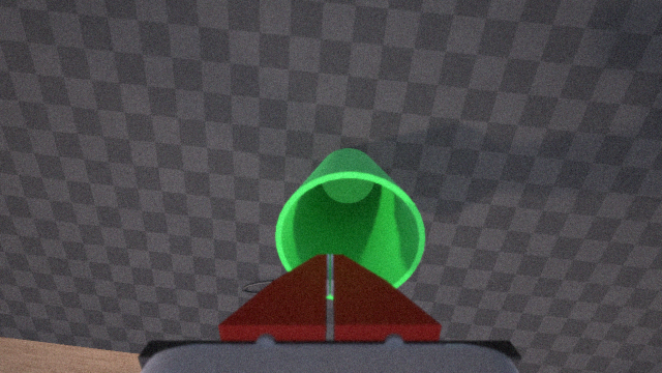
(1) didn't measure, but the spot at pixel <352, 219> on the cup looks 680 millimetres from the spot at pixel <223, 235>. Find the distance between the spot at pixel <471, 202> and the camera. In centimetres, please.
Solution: ~24.3 cm
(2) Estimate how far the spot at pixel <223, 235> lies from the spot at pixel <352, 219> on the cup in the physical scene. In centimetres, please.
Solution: ~14.2 cm
